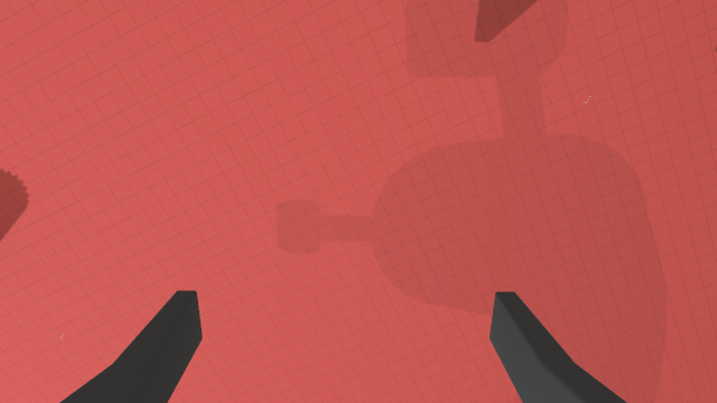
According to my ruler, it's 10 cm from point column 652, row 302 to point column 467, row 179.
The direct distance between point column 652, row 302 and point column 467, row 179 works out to 10 cm.
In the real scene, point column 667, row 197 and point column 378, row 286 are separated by 12 cm, point to point.
